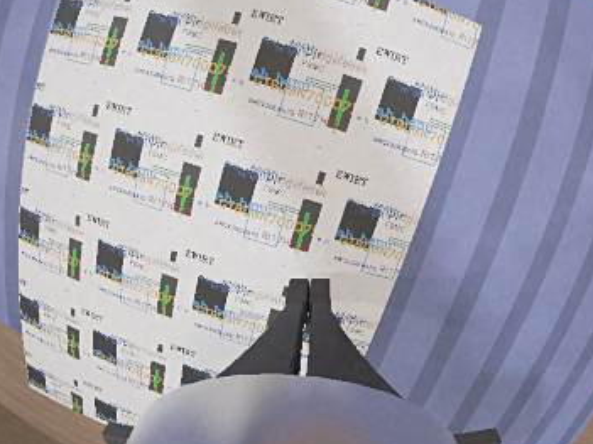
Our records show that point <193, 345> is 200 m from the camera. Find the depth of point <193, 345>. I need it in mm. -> 200 m can't be right. It looks like about 199 millimetres.
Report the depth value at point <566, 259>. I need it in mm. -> about 175 millimetres
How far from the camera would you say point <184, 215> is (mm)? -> about 179 millimetres
